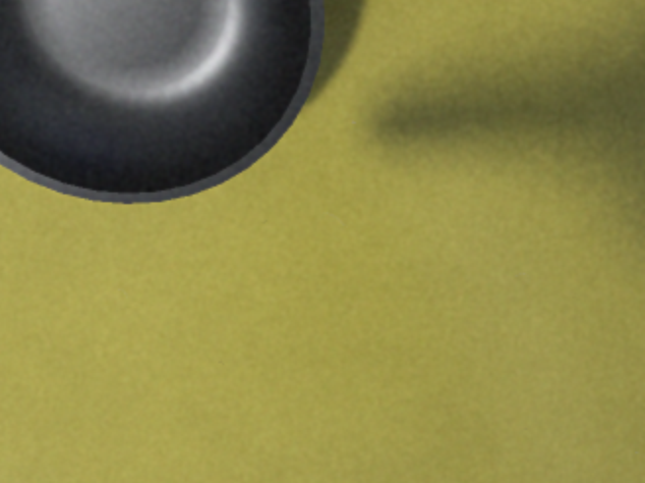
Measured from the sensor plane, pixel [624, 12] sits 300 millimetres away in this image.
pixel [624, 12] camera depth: 300 millimetres.
